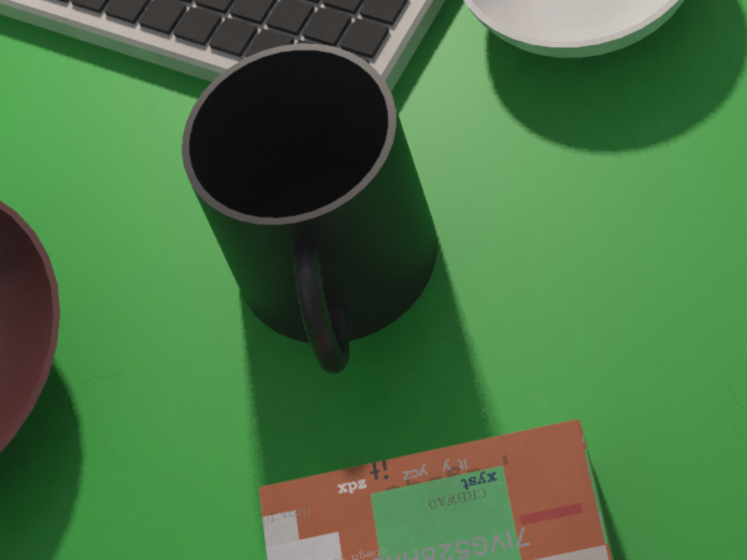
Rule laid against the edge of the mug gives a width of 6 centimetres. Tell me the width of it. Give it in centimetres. 6 cm
